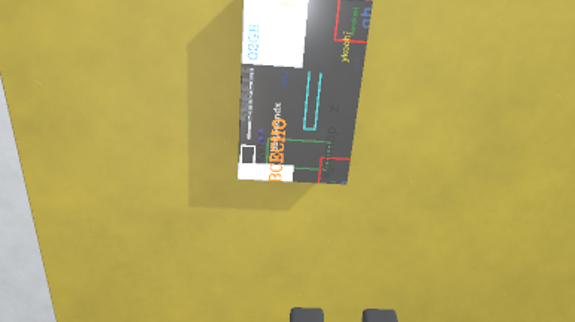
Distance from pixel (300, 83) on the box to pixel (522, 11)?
192 mm
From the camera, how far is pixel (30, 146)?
388 mm
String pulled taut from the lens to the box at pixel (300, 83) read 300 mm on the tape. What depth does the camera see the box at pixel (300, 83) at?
300 mm
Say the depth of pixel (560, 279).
434 mm
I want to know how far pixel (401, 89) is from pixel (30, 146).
300 mm
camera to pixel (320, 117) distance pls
311 mm
